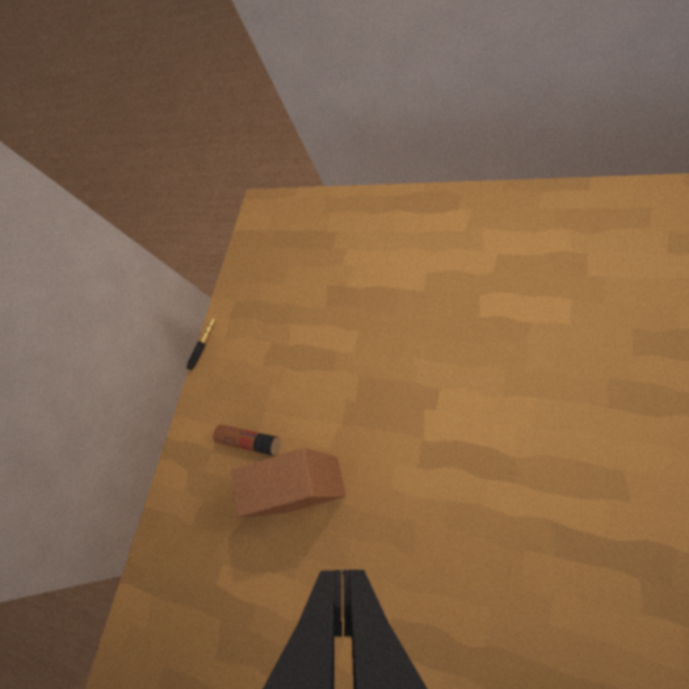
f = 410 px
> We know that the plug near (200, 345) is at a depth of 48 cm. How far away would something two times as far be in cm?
96 cm
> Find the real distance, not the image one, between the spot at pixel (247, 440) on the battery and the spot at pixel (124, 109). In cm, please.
231 cm
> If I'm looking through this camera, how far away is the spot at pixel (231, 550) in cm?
39.6 cm
